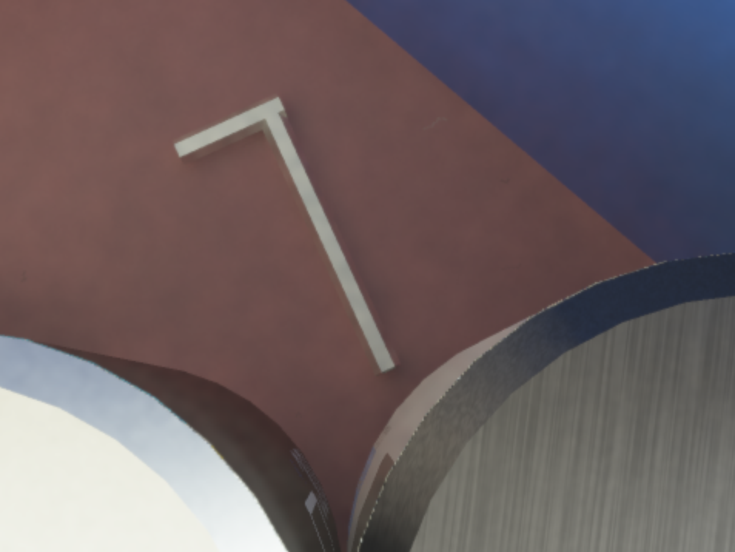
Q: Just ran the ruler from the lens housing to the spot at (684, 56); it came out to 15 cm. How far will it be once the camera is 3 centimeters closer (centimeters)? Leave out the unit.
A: 12
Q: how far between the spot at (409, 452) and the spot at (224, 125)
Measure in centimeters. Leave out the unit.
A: 11.3
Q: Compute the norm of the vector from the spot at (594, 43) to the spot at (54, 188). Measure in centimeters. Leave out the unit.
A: 10.2
